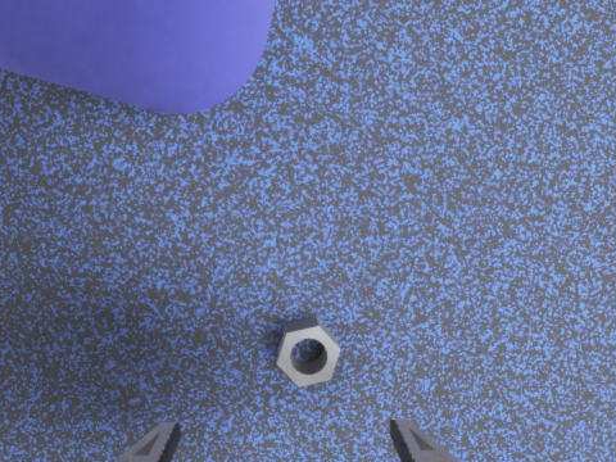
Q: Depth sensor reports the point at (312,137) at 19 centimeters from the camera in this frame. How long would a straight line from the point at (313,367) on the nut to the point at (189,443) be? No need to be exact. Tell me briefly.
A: Straight line: 8 centimeters.
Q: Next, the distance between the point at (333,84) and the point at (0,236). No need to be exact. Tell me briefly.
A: 18 centimeters
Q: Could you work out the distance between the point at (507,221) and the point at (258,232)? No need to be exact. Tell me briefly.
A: Straight line: 12 centimeters.
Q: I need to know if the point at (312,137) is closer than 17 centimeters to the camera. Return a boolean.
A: false
